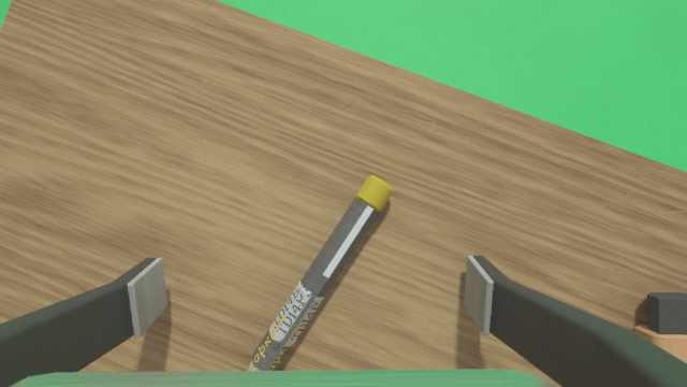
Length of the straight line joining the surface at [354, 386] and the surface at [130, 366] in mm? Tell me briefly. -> Roughly 135 mm.
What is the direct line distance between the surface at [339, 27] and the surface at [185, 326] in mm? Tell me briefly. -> Approximately 130 mm.
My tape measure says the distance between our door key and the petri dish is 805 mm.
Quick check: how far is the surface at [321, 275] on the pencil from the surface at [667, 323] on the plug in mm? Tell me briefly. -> 119 mm
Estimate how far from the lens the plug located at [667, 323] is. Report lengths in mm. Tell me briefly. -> About 137 mm.
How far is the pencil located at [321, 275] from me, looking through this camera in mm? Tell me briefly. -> Roughly 145 mm.
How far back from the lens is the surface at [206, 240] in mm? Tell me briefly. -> 157 mm.
